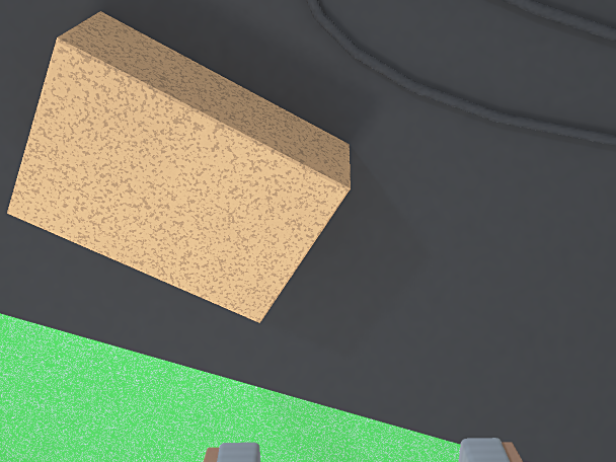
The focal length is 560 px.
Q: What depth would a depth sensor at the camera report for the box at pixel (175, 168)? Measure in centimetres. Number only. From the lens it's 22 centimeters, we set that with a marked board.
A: 22
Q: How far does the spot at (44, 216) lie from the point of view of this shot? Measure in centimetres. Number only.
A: 23.5
